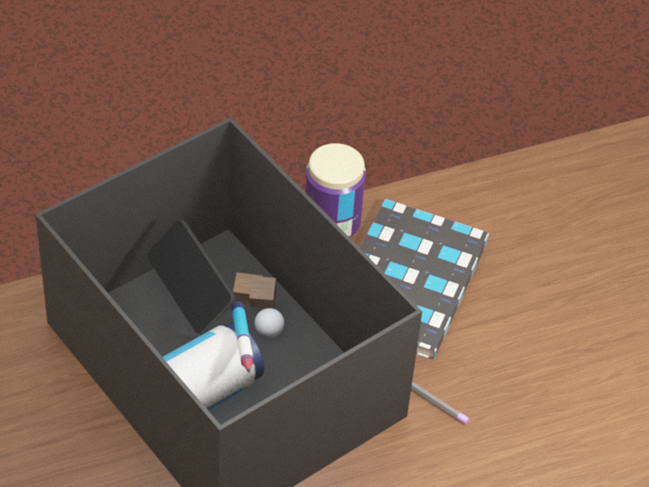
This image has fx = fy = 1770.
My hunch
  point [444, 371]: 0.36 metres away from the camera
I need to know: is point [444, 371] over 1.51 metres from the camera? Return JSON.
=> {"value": true}
